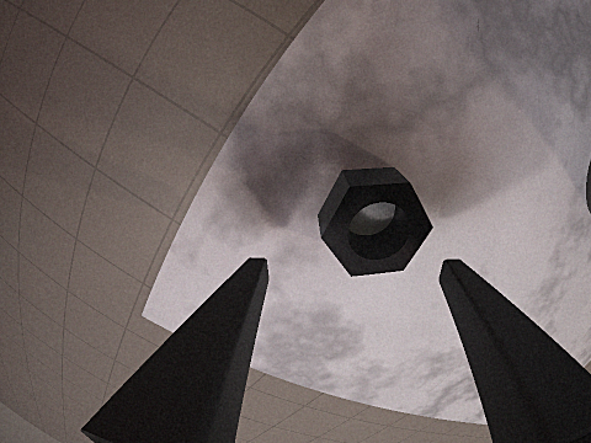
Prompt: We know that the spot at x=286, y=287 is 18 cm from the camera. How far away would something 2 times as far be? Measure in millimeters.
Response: 360 millimeters.

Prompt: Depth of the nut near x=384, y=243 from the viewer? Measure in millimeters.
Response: 152 millimeters.

